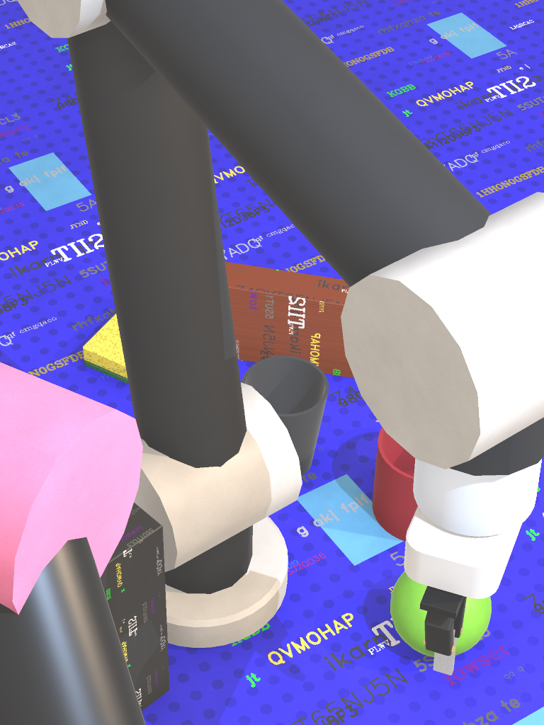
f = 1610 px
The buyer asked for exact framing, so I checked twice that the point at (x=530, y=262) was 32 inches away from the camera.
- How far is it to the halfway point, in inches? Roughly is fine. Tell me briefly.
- That comes to 16 inches.
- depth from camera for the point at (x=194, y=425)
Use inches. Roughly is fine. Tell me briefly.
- The camera is 46 inches from the point at (x=194, y=425).
